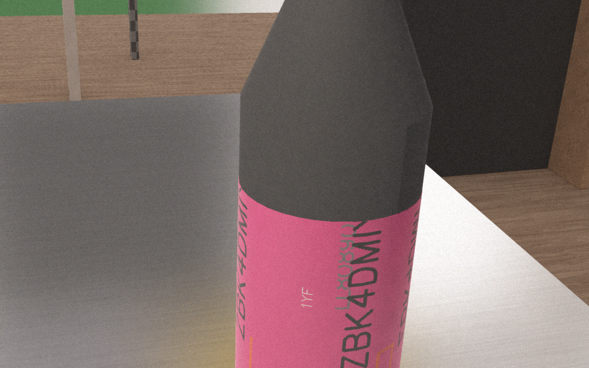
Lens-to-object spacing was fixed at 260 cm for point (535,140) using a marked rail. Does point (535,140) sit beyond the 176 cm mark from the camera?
Yes.
